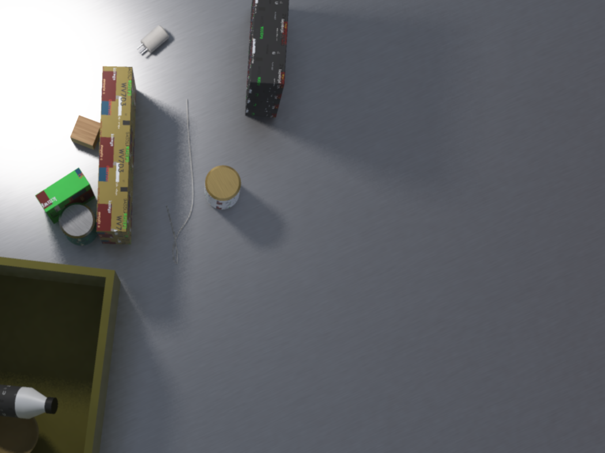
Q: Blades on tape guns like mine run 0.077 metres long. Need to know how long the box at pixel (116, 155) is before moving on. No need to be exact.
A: approx. 0.3 metres
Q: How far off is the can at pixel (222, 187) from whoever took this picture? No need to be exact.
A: approx. 2.9 metres
